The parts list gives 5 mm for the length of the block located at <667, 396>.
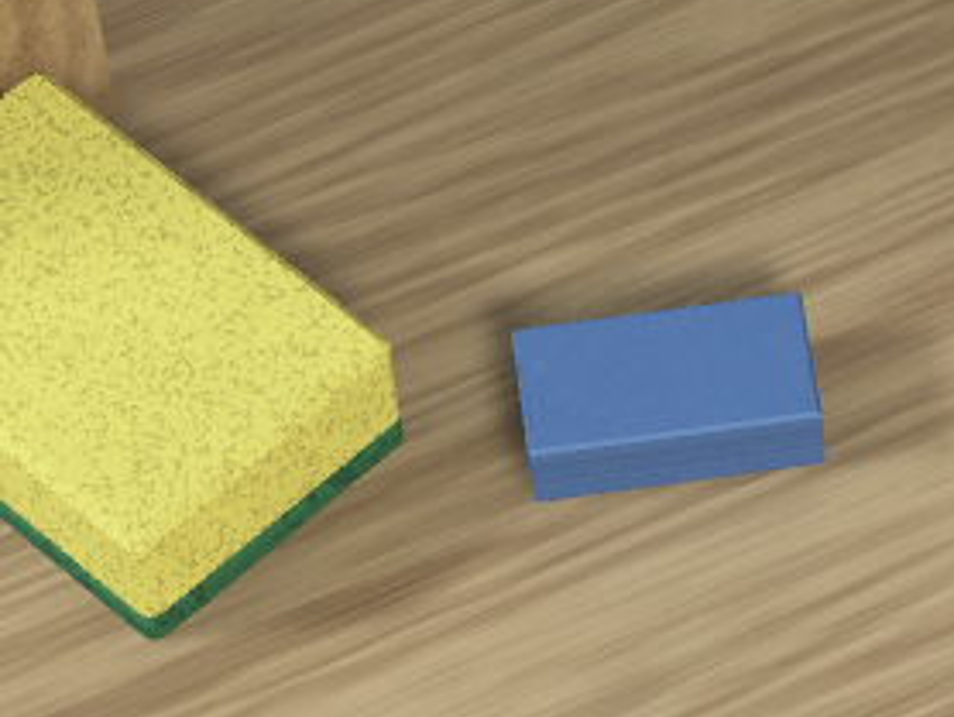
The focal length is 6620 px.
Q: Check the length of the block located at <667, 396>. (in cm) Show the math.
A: 5 mm can't be right, so I'll go by the picture.
Depth ≈ 114.8 cm
Opposite edges: (522, 416), (815, 376)
Span in the image = √((815 − 522)² + (416 − 376)²) = 296 px
Physical span = depth × span in the image ÷ focal length = 114.8 × 296 ÷ 6620 = 5.1 cm
